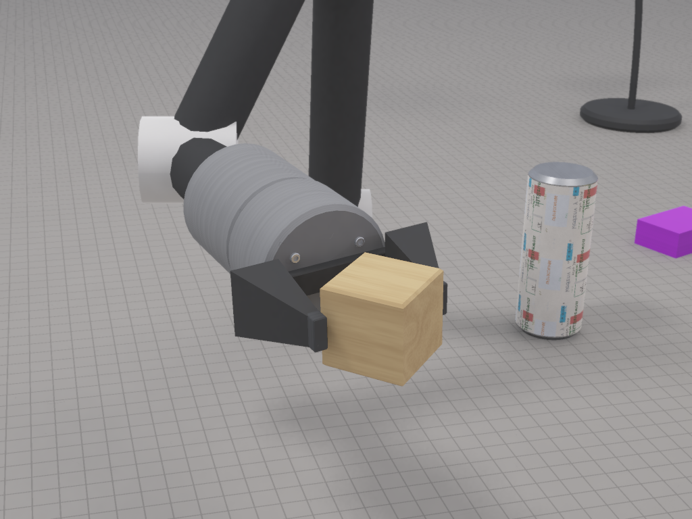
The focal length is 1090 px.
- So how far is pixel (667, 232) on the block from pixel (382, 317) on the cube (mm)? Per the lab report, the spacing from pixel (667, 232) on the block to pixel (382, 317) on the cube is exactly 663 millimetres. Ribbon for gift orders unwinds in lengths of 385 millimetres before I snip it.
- 663 millimetres
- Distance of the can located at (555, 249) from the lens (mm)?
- approximately 837 millimetres
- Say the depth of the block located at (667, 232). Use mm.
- approximately 1043 millimetres
